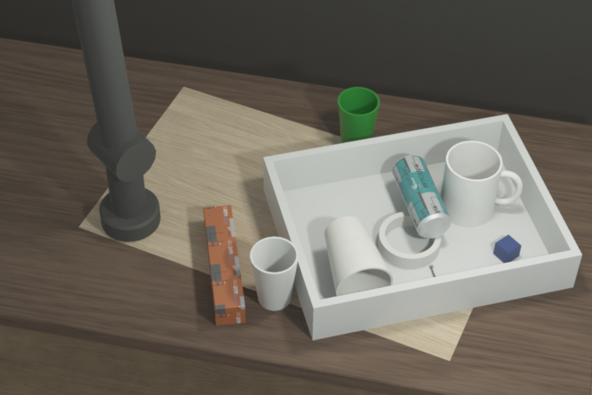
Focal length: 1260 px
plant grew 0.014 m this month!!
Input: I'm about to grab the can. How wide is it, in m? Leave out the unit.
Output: 0.05
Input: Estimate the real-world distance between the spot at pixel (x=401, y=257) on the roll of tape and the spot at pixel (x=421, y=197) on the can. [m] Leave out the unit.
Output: 0.09
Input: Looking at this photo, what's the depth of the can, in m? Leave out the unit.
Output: 1.87
